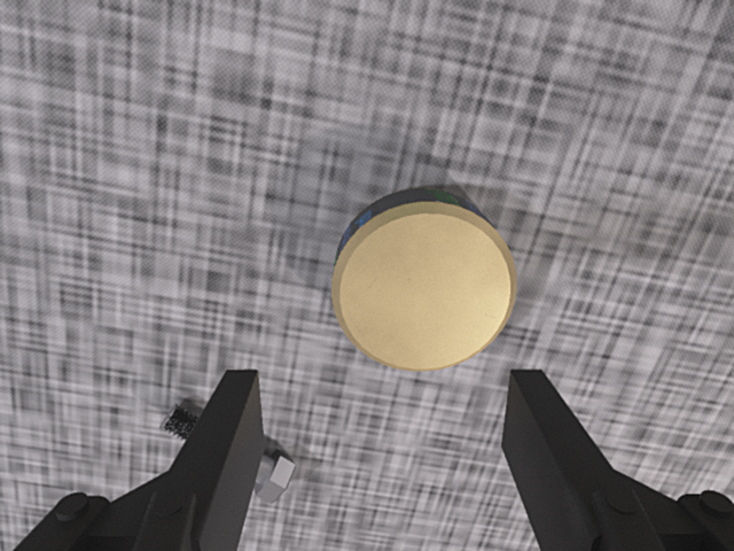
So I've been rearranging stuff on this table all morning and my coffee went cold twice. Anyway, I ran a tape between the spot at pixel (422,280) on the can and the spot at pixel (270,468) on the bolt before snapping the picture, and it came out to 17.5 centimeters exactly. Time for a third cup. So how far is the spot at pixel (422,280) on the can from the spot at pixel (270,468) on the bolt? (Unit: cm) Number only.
17.5

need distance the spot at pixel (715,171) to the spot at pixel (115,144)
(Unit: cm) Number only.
33.4

